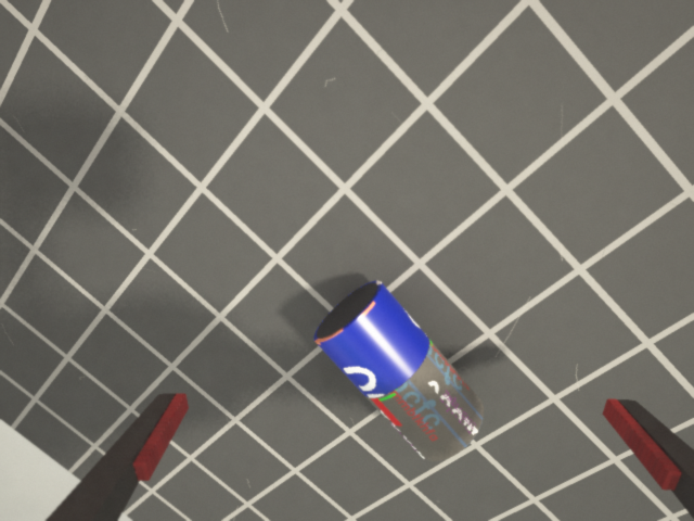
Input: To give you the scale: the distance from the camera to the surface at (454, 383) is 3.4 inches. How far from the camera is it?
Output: 3.4 inches.
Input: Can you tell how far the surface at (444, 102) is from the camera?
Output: About 3.1 inches.
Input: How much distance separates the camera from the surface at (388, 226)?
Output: About 3.6 inches.
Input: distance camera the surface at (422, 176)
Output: About 3.4 inches.
